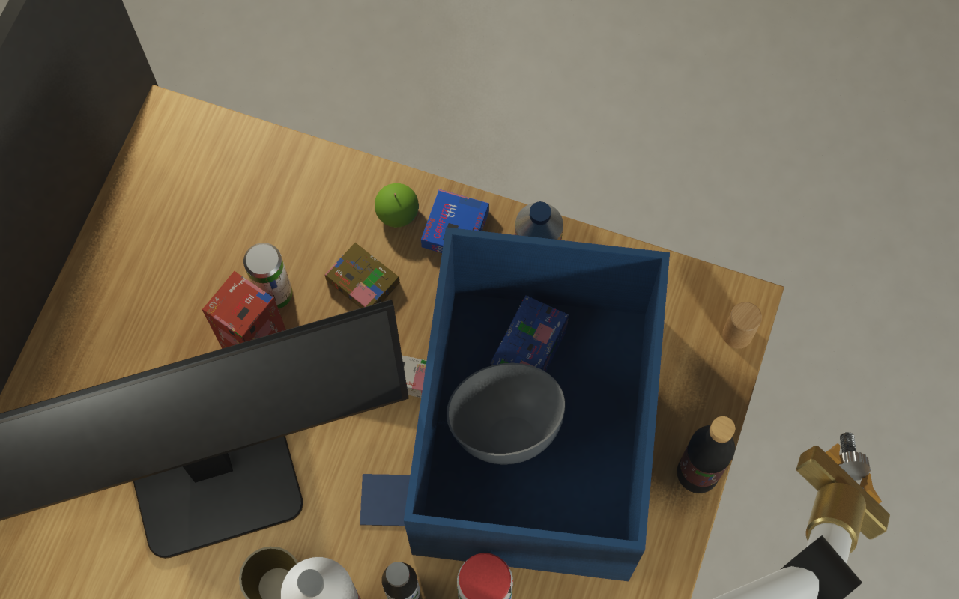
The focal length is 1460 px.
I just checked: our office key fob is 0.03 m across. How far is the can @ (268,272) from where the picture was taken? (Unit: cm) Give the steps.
Real size ≈ 5.0 cm
Edge pixels: (252, 282), (285, 268)
Size in the image = √((285 − 252)² + (282 − 268)²) = 36 px
Distance = focal length × real size / size in the image = 1460 × 5.0 / 36 = 202.8 cm
